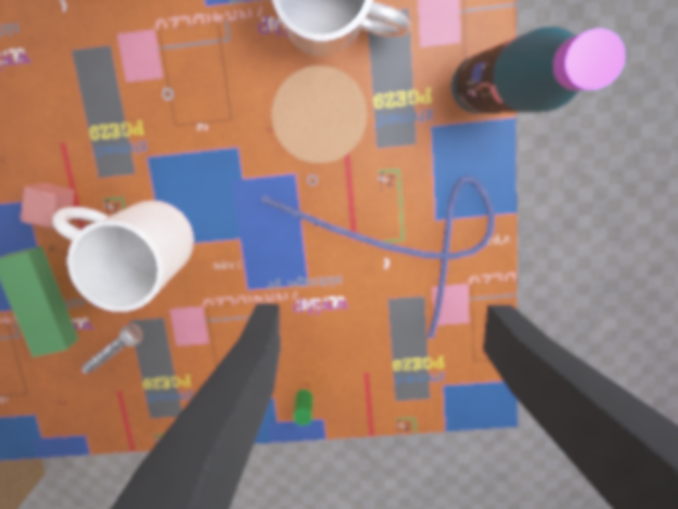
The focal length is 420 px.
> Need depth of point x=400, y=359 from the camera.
47cm
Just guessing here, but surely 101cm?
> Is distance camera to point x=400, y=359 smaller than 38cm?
Nope
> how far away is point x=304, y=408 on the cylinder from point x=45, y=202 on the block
32cm
